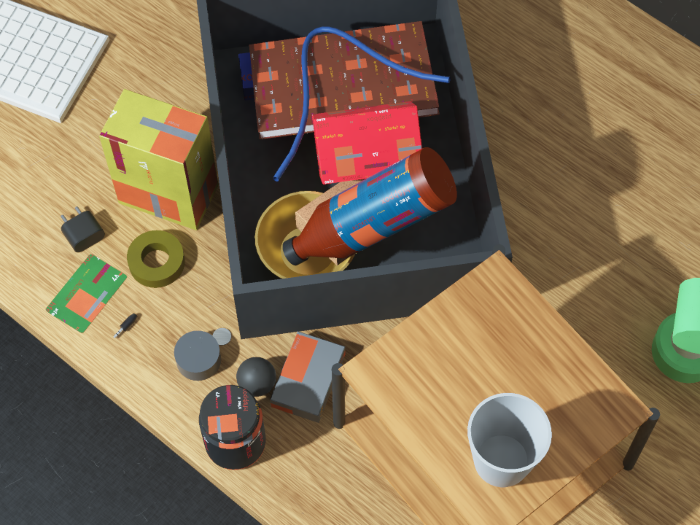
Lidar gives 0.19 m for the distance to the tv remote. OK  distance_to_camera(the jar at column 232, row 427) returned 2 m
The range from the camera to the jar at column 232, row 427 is 2 m.
